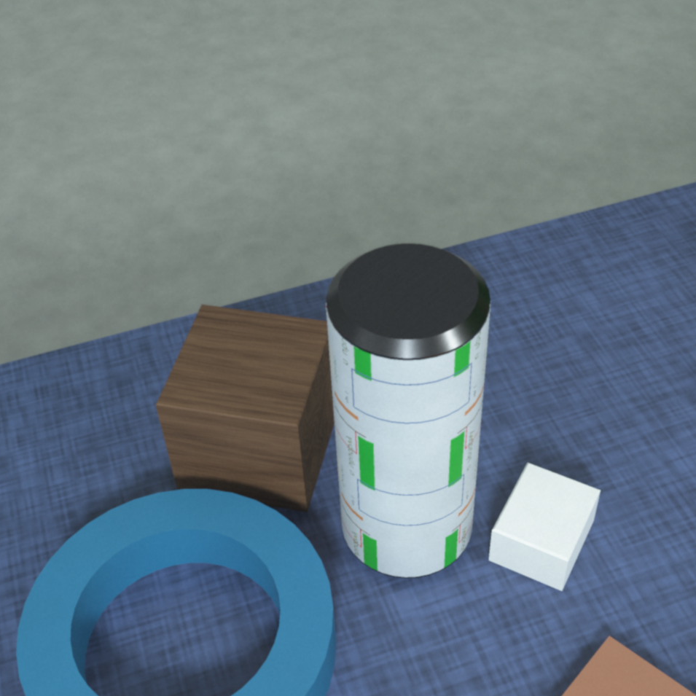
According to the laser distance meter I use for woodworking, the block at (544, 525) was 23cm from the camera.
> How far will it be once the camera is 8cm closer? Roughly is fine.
That comes to 15cm.
